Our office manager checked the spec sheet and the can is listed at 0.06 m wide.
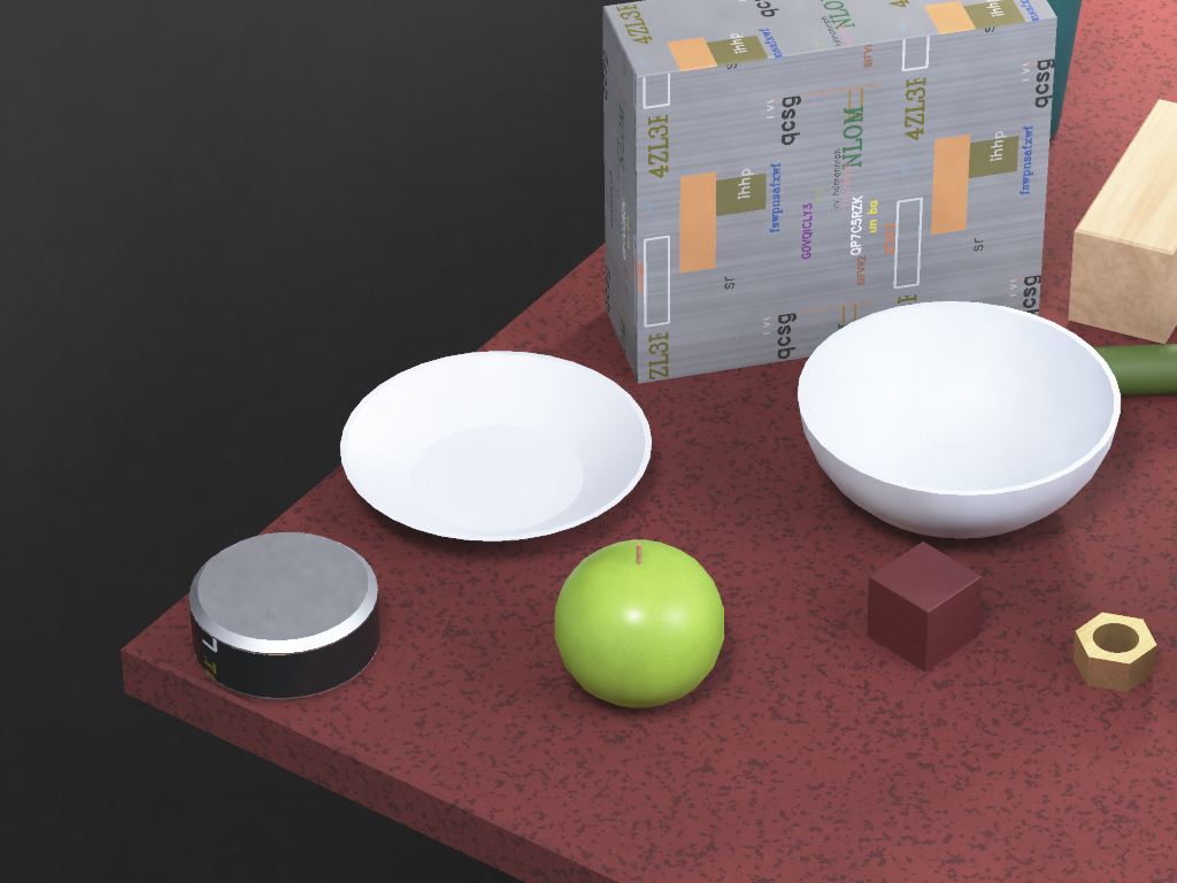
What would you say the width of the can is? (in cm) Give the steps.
Real size = 6.0 cm, as given
There's nothing to calculate: the width is 6.0 cm.
